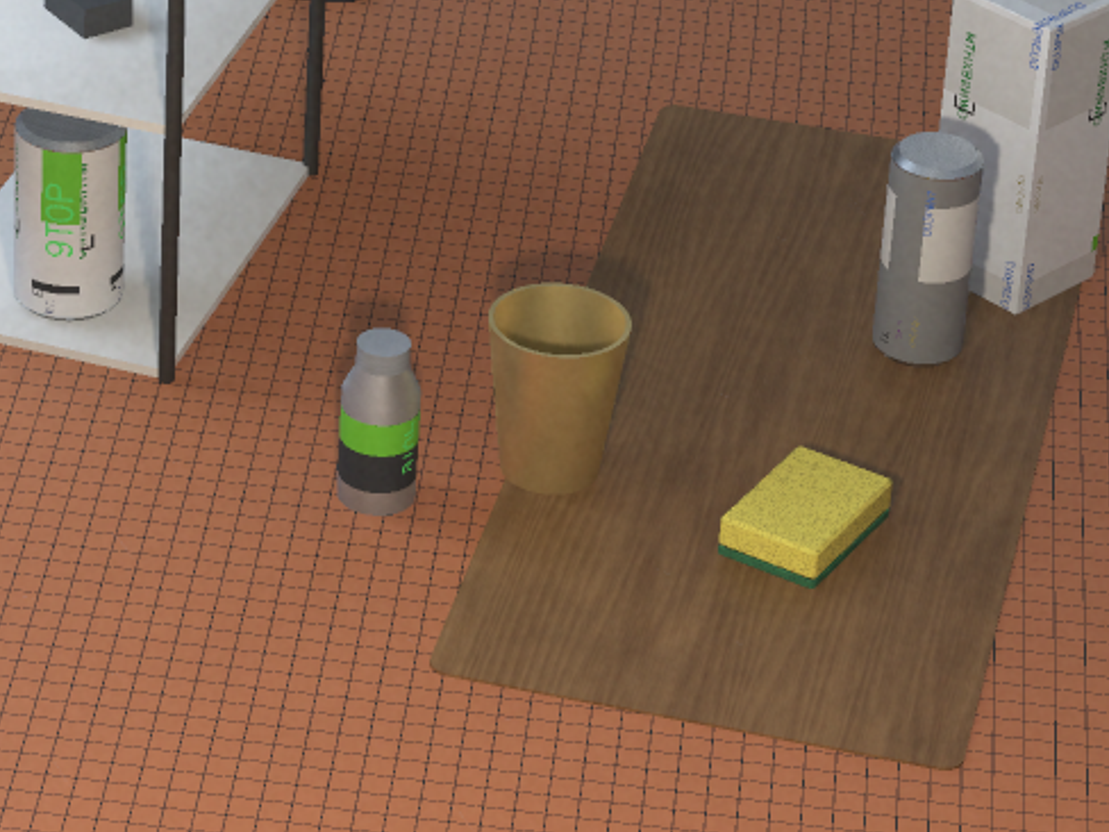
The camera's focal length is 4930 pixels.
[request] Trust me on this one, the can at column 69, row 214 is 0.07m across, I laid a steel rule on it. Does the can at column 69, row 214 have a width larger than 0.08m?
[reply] no
